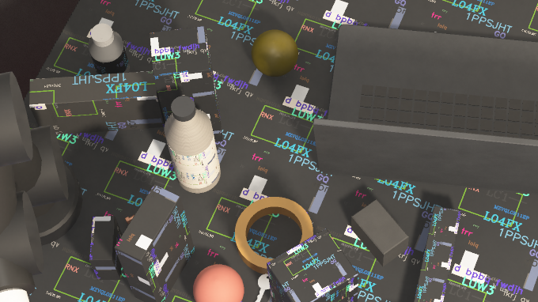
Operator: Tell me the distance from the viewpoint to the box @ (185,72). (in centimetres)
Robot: 169
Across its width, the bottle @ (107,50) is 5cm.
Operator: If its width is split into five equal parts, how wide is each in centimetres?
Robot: 1
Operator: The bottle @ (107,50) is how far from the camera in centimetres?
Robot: 201
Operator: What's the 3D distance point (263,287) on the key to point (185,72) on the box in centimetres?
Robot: 34
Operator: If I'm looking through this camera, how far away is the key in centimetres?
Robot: 194
